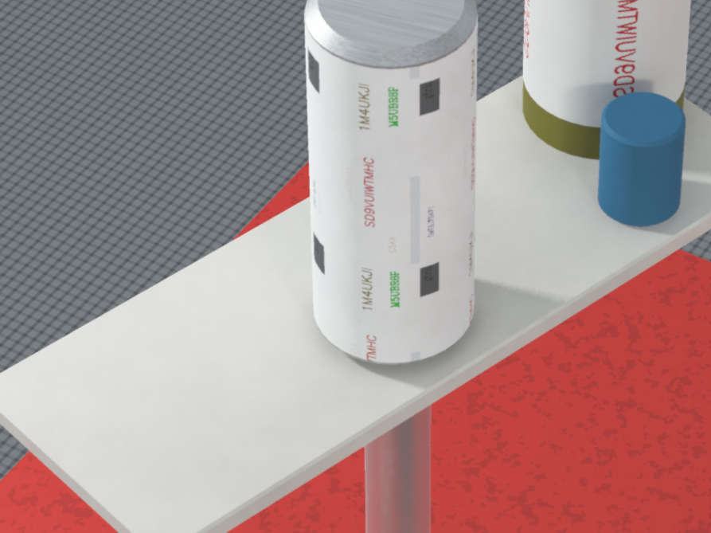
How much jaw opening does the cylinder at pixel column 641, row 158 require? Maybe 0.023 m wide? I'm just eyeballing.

Approximately 0.028 m

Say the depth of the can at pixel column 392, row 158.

Approximately 1.024 m

